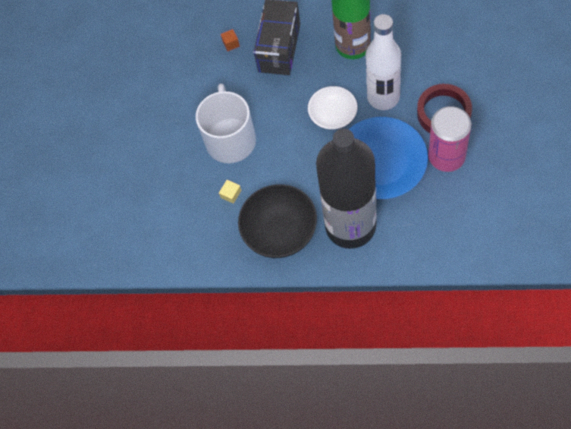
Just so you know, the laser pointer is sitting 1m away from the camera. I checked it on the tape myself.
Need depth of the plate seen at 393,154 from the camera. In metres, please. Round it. 1.6m
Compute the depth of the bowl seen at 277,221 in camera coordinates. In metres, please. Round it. 1.5m
